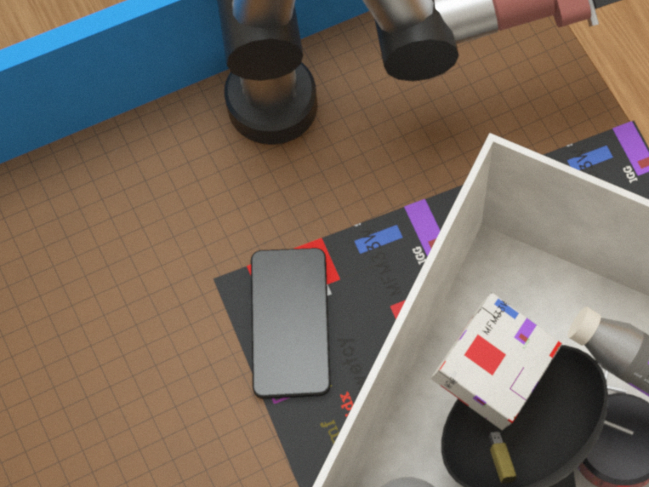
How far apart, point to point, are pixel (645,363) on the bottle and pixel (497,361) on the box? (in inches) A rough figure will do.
5 inches.
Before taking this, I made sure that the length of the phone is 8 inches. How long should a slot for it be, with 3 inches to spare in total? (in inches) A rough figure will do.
11 inches.
